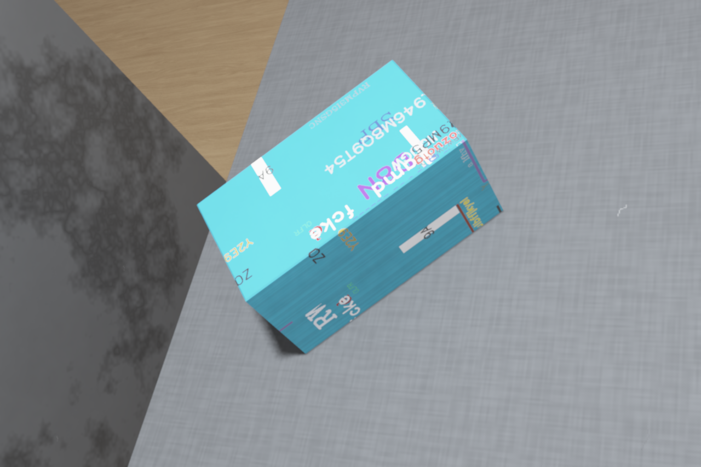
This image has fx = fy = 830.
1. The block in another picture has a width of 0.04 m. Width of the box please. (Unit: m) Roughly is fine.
I'd say 0.13 m.
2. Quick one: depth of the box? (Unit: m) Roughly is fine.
Looks like 0.41 m.
